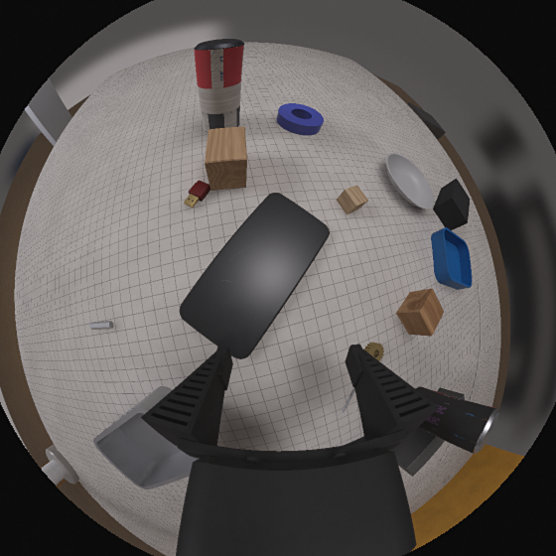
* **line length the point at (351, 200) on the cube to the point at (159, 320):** 9.2 in
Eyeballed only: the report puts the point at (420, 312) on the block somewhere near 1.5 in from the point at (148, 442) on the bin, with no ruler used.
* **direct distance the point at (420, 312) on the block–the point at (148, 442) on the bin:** 13.2 in
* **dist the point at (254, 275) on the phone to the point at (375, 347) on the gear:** 5.8 in
